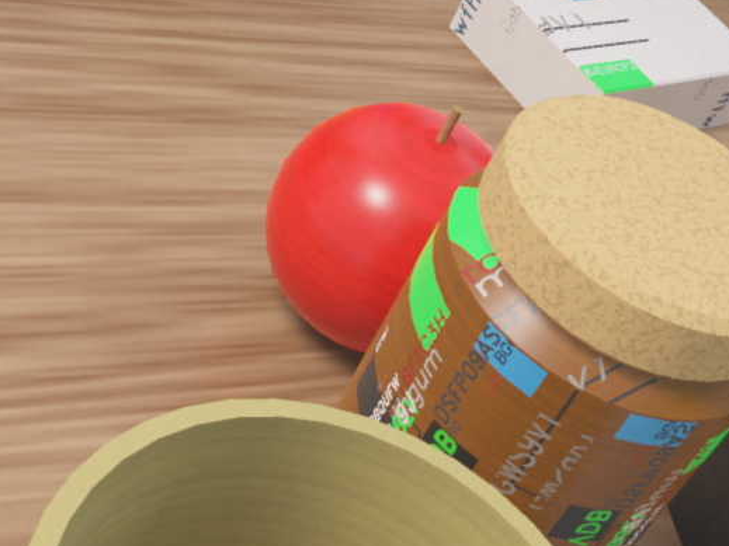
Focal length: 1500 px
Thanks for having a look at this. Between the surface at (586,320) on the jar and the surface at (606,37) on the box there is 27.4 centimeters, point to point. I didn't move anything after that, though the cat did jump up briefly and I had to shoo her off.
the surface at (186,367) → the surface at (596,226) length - 14.2 centimeters
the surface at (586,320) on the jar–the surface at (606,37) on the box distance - 27.4 centimeters
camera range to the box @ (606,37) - 50.1 centimeters
